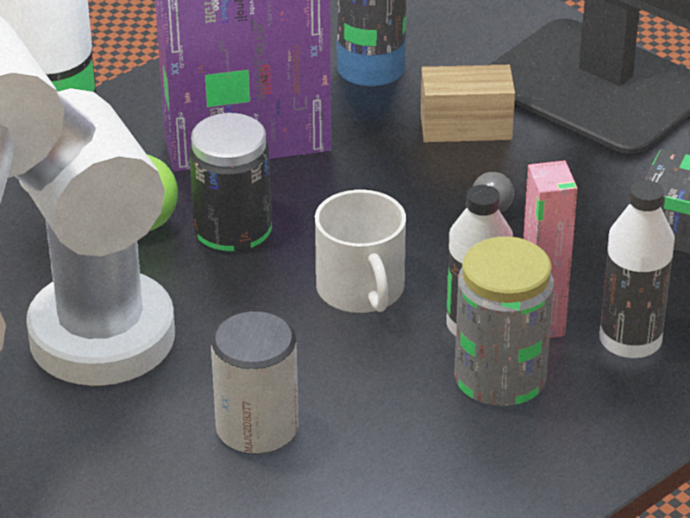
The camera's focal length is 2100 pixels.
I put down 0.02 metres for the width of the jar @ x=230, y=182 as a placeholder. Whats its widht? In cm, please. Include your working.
Distance from the camera ~ 205.3 cm
Edge pixels: (192, 184), (269, 180)
Span in the image = sqrt((269 - 192)**2 + (184 - 180)**2) = 77 px
Physical span = distance from the camera * span in the image / focal length = 205.3 * 77 / 2100 = 7.5 cm
